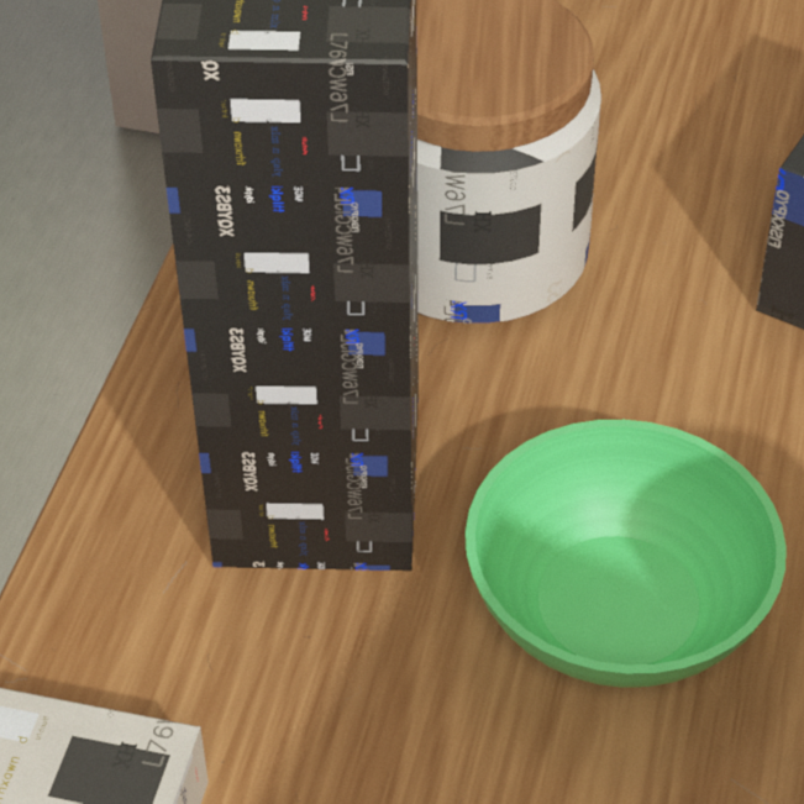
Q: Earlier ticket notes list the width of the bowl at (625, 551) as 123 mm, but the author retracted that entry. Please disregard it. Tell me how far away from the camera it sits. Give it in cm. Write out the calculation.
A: True size ≈ 9.7 cm
Opposite edges: (467, 553), (784, 553)
Apparent size = 784 − 467 = 317 px
Focal length ≈ 2030 px
Distance = focal length × true size ÷ apparent size = 2030 × 9.7 ÷ 317 = 62.1 cm
